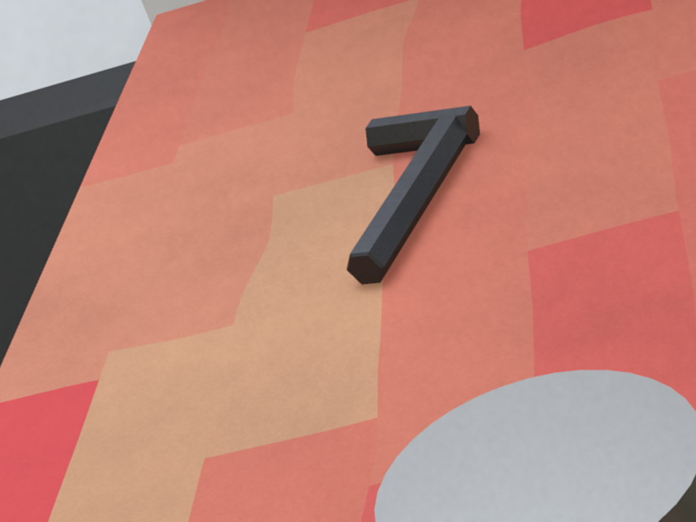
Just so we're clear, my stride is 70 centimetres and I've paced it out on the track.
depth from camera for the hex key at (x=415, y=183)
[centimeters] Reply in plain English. Roughly 42.5 centimetres from the viewpoint.
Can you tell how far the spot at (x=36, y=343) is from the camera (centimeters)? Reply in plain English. It's roughly 43.6 centimetres from the lens.
